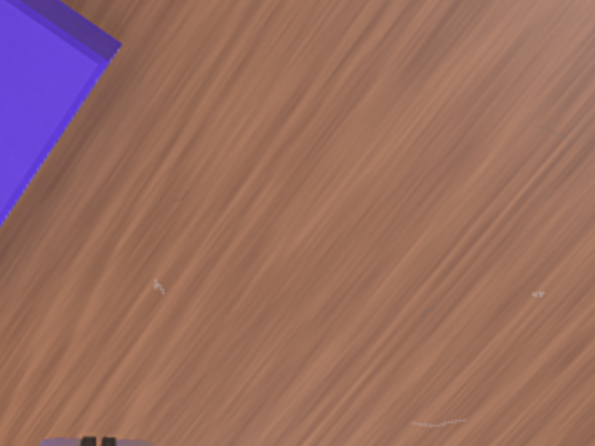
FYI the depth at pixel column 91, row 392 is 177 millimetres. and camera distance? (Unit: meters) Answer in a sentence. The depth is 0.177 m.
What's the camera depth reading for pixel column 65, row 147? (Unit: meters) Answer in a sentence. The camera is 0.16 m from pixel column 65, row 147.
